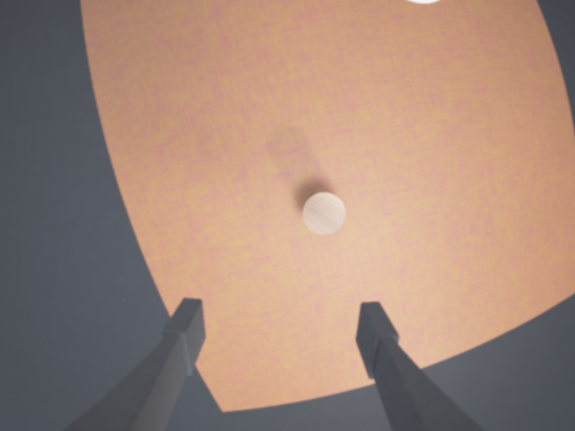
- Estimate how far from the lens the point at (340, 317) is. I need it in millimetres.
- The point at (340, 317) is at a depth of 320 mm.
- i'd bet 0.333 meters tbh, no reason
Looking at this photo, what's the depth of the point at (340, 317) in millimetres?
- The range from the camera to the point at (340, 317) is 320 mm.
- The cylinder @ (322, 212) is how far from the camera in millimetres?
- The distance between the lens and the cylinder @ (322, 212) is 264 mm.
